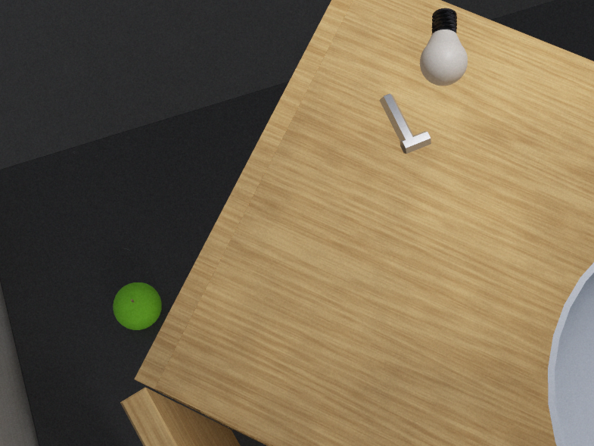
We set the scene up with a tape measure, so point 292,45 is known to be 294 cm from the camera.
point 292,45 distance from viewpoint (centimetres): 294
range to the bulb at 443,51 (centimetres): 53
